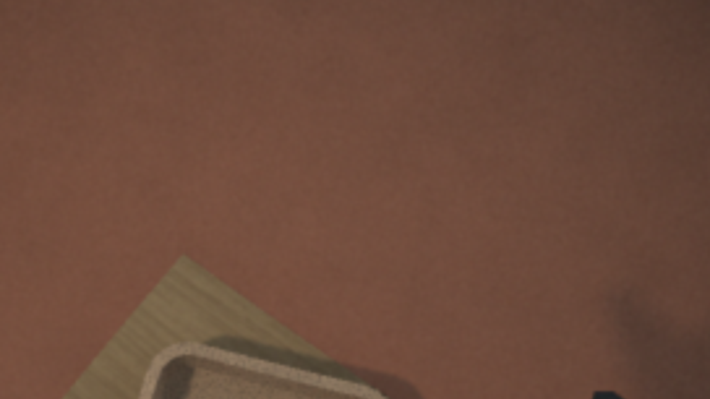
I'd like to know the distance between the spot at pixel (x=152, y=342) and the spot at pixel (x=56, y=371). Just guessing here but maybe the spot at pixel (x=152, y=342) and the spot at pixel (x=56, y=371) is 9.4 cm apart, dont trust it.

7 cm

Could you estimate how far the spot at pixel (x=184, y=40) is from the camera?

54.9 cm

